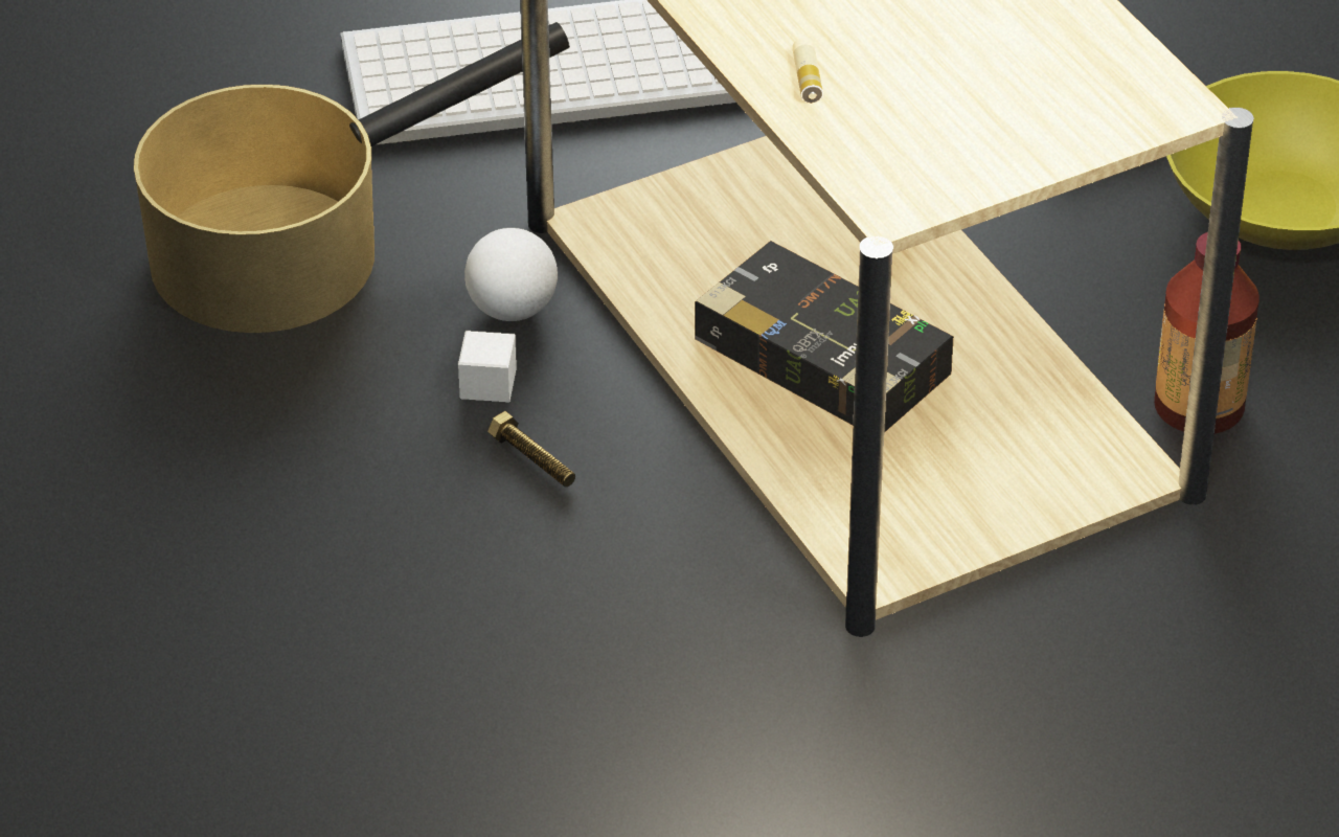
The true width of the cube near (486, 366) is 0.04 meters.
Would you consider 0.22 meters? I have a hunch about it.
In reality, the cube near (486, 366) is 0.04 meters wide.
